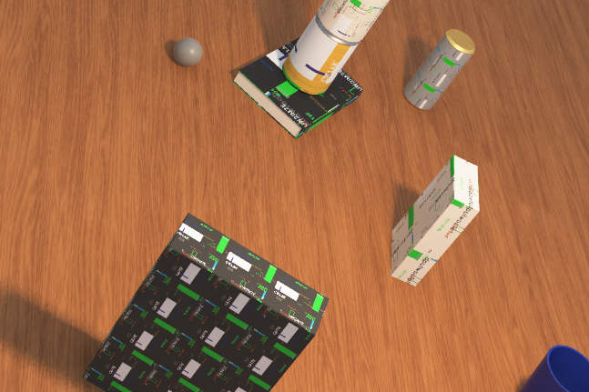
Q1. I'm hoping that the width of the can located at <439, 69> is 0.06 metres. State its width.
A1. 0.05 metres.

